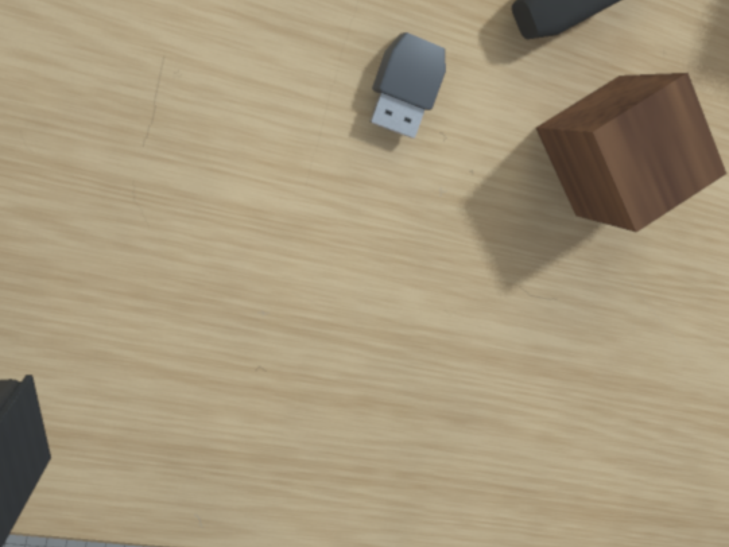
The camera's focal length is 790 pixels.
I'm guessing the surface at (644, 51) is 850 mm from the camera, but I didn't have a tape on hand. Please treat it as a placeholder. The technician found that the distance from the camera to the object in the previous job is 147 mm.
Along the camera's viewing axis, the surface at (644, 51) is 251 mm out.
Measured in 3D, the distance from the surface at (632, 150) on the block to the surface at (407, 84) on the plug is 65 mm.
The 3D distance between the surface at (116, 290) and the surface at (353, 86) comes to 89 mm.
